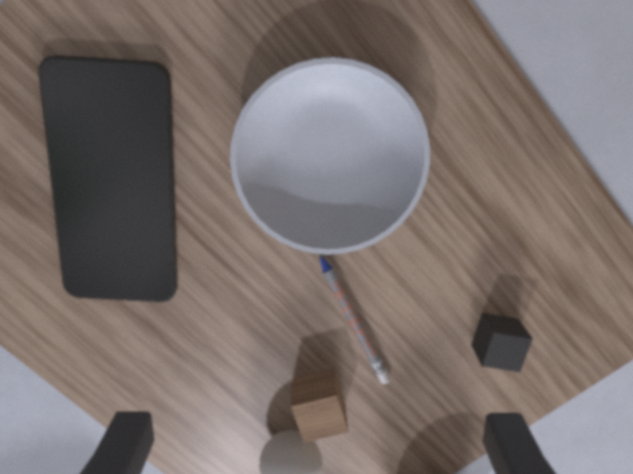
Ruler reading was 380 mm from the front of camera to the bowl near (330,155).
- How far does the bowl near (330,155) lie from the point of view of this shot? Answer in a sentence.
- That's 380 mm.
